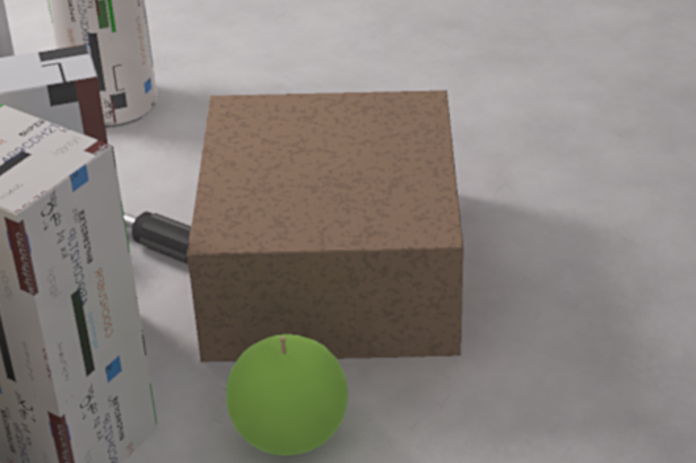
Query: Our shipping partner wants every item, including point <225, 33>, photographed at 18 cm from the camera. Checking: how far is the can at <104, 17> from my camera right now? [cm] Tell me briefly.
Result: Measured from the camera, the can at <104, 17> is 96.7 cm away.
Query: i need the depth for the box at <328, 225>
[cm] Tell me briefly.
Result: The distance from the camera to the box at <328, 225> is 78.9 cm.
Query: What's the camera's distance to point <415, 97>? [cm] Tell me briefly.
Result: The camera sees point <415, 97> at a depth of 89.3 cm.
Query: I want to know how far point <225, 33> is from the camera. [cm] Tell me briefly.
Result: The camera is separated from point <225, 33> by 112.7 cm.
